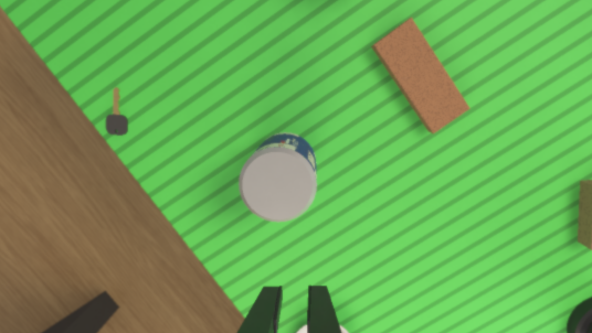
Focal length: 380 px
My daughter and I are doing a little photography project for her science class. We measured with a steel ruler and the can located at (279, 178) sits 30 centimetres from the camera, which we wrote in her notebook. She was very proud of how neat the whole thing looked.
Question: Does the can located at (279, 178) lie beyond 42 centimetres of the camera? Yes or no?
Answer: no

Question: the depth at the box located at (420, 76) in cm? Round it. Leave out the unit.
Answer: 35

